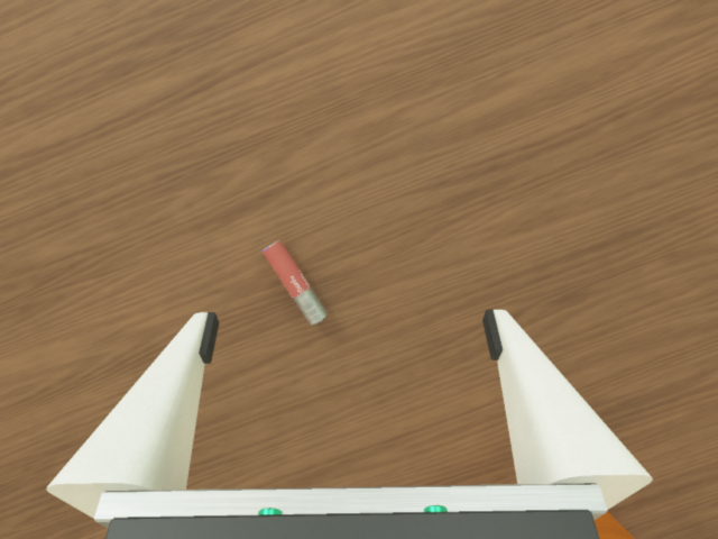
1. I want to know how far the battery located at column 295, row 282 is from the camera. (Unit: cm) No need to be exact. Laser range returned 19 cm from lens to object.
I'll go with the given 19 cm.
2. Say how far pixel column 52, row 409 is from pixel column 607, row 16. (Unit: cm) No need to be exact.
It comes to 28 cm.
